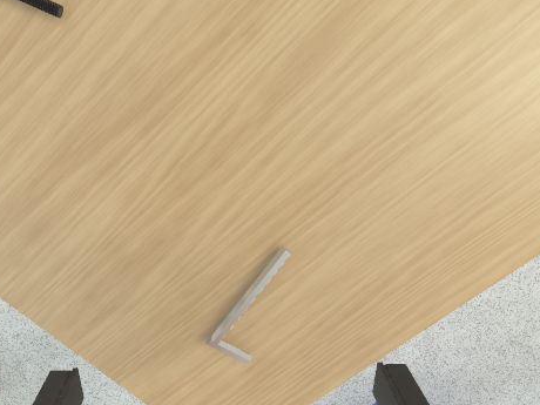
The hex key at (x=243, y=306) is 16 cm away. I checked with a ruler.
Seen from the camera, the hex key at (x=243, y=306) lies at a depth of 16 cm.
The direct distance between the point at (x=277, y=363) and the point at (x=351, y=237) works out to 6.5 cm.
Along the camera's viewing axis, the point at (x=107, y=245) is 14.8 cm out.
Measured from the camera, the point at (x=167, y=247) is 15.2 cm away.
